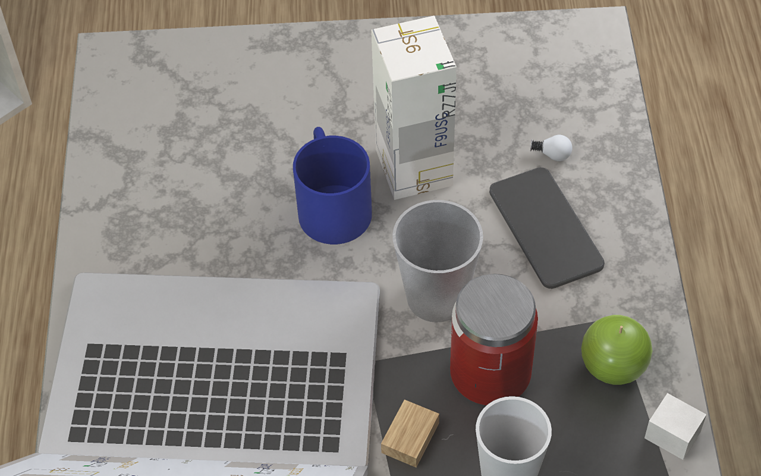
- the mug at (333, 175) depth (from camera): 5 ft
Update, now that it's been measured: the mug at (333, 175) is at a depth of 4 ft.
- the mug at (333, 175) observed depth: 4 ft
